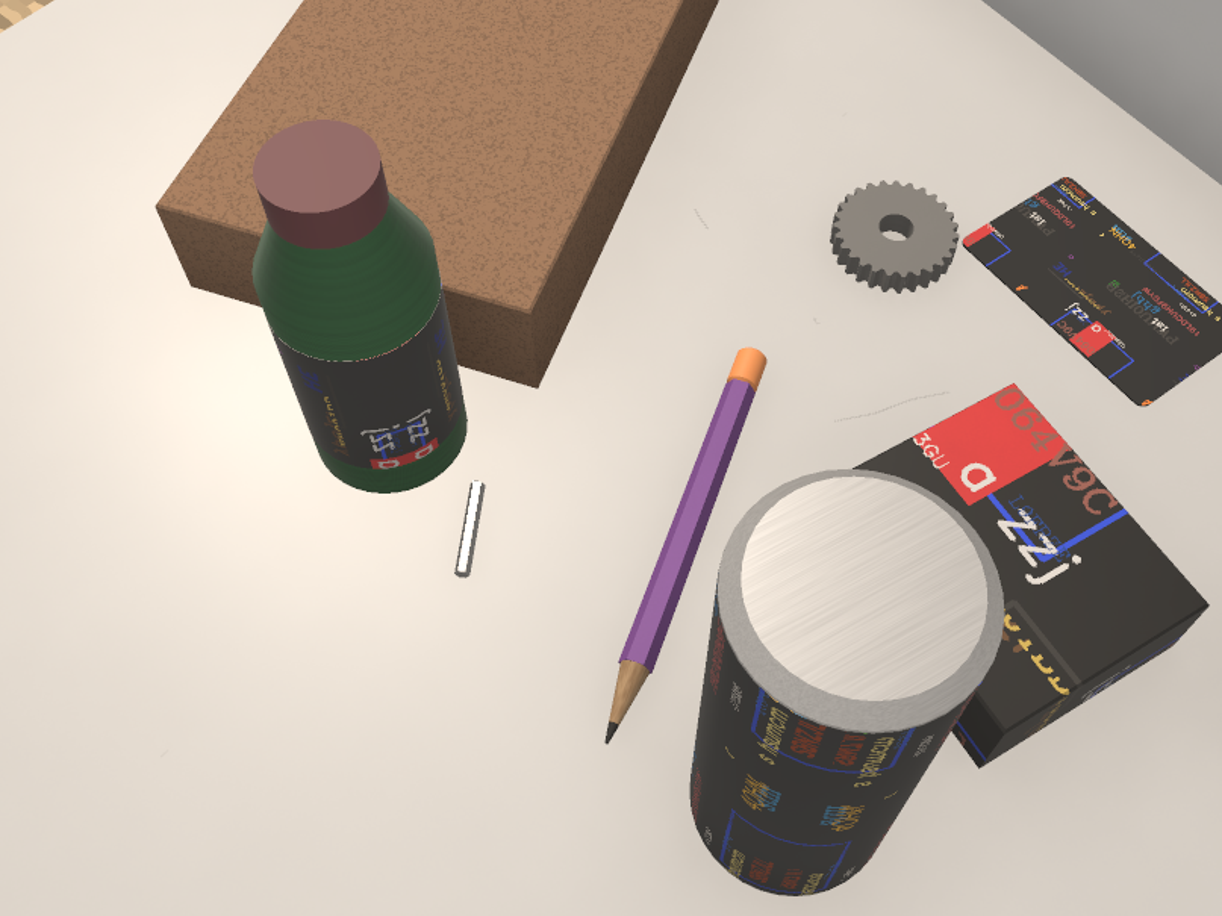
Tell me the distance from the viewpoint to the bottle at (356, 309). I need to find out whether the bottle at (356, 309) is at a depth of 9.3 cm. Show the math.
Physical span ≈ 4.6 cm
Endpoints: (272, 336), (440, 274)
Span in the image = sqrt((440 - 272)^2 + (336 - 274)^2) = 179 px
Focal length ≈ 1310 px
Depth = focal length * physical span / span in the image = 1310 * 4.6 / 179 = 33.7 cm
